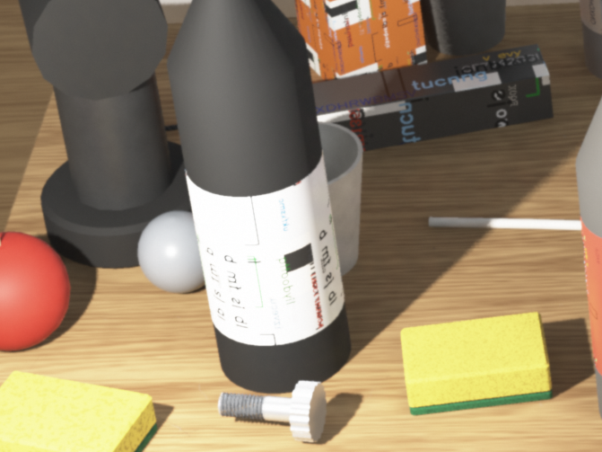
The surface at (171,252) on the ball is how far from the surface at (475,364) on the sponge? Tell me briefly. I'd say 0.24 m.
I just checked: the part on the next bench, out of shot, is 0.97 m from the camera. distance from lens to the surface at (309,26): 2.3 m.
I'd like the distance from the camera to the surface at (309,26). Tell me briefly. 2.3 m, as you mentioned.
